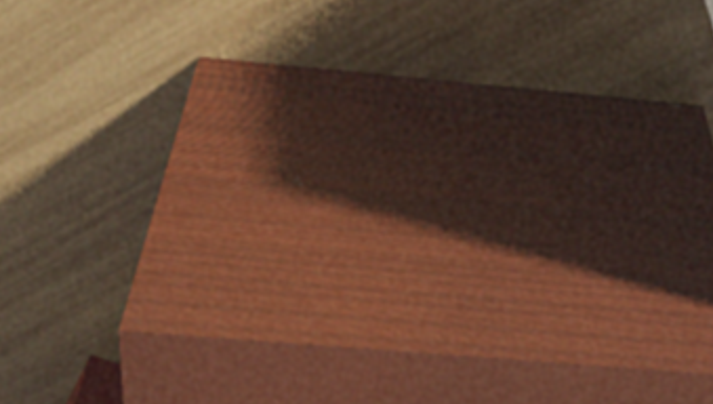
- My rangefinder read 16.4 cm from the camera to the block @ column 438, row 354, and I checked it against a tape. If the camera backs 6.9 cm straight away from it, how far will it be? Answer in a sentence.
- Going by the figure you gave, it's 23.3 cm.
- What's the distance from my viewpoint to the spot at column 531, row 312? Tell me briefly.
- Depth: 17.1 cm.
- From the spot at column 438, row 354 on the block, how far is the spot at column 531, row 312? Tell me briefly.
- Straight line: 1.5 cm.
